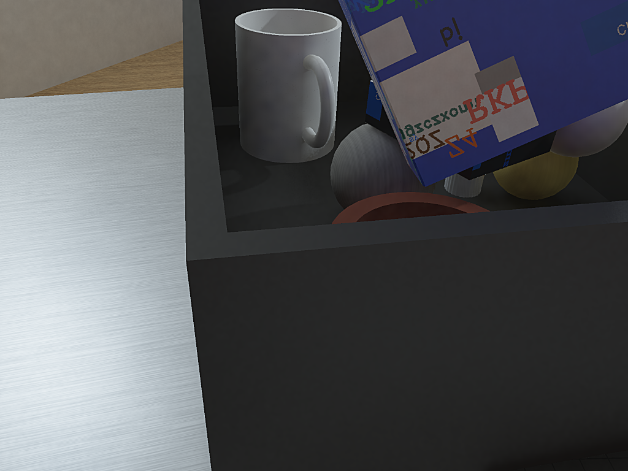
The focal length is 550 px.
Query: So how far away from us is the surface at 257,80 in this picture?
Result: I'd say 398mm.
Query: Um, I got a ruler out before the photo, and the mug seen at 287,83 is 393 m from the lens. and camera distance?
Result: That 393 m doesn't fit this picture. I'd estimate 393mm.
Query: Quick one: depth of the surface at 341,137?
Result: 472mm.
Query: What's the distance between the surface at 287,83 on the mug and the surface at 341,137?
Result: About 93mm.
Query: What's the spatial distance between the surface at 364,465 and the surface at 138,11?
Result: My estimate is 3652mm.
